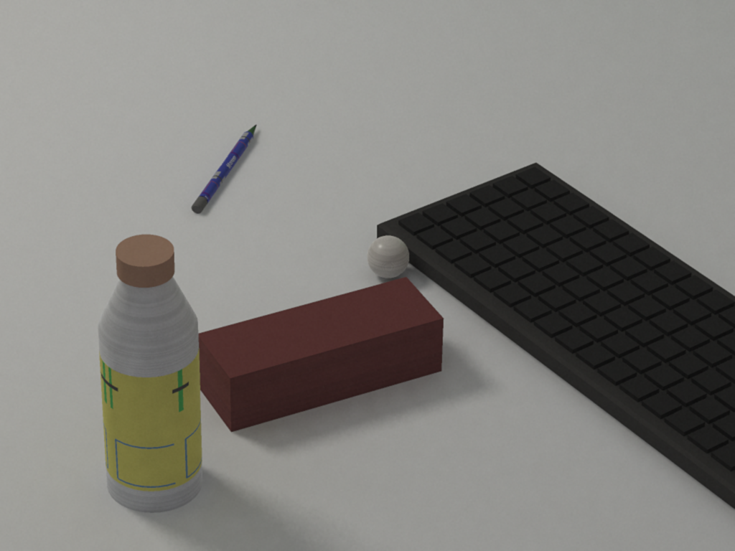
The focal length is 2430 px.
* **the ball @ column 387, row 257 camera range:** 148 cm
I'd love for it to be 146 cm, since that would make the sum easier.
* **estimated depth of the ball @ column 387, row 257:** 148 cm
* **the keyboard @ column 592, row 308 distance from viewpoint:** 145 cm
